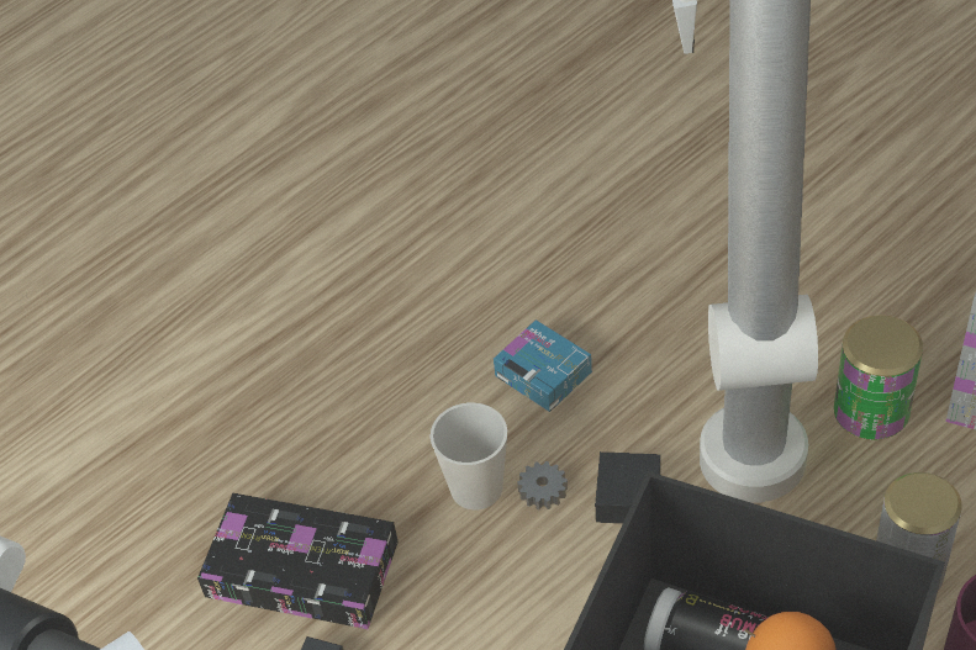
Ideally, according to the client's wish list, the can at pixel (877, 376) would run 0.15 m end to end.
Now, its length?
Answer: 0.12 m
